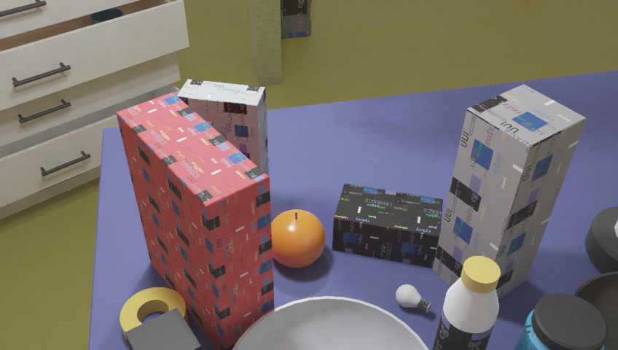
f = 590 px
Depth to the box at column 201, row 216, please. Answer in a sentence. The box at column 201, row 216 sits about 466 mm away.
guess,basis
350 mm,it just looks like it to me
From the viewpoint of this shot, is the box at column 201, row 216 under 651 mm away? Yes
